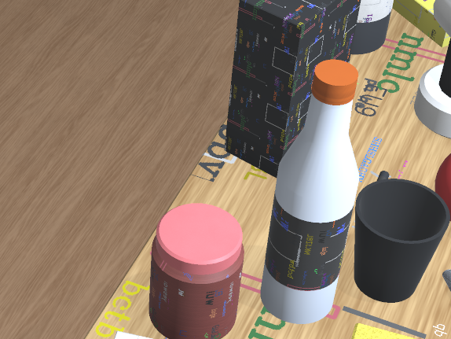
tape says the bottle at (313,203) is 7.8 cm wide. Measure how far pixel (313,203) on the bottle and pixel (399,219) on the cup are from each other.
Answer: approximately 19.9 cm
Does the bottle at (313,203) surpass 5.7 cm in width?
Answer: yes
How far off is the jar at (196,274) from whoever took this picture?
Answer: approximately 113.6 cm
